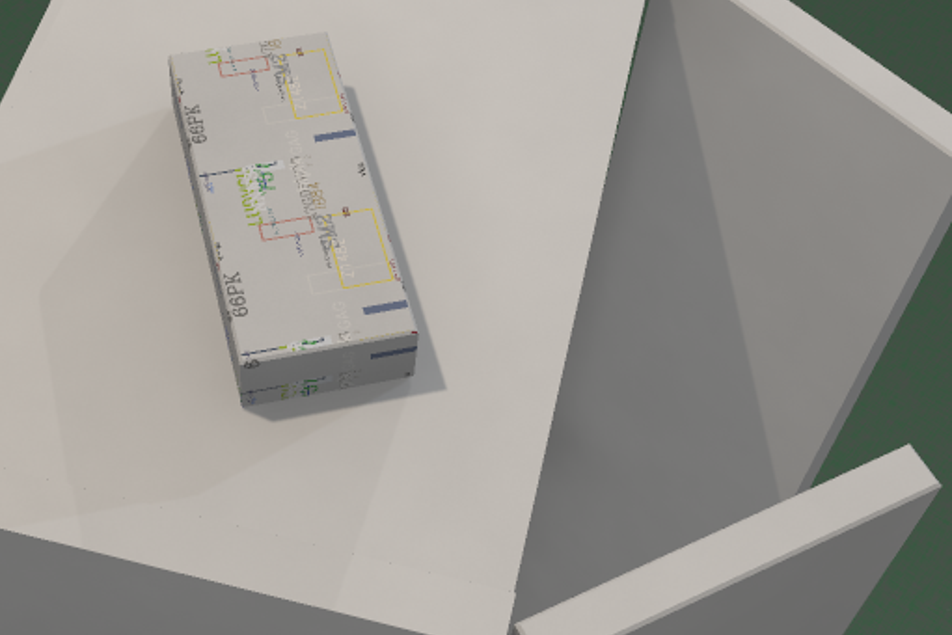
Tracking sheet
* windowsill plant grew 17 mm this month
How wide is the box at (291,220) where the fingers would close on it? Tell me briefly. I'd estimate 47 mm.
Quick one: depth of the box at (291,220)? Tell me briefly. Looks like 451 mm.
